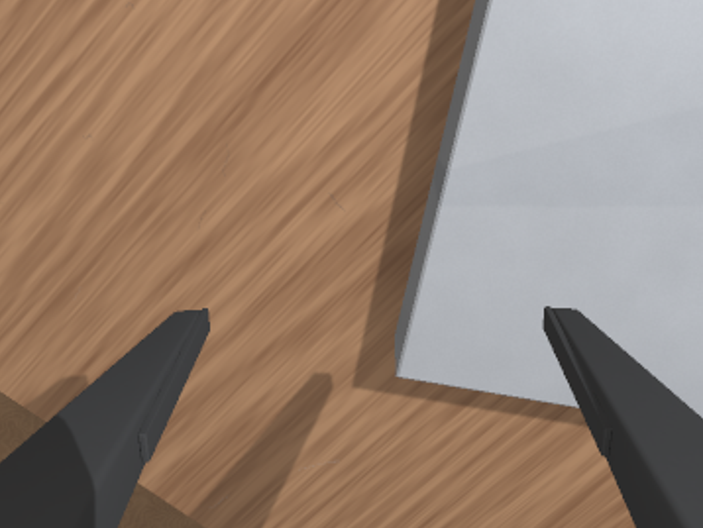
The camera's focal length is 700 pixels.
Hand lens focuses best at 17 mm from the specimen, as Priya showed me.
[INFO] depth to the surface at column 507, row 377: 215 mm
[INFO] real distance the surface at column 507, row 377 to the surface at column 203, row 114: 122 mm
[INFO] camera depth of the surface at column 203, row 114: 211 mm
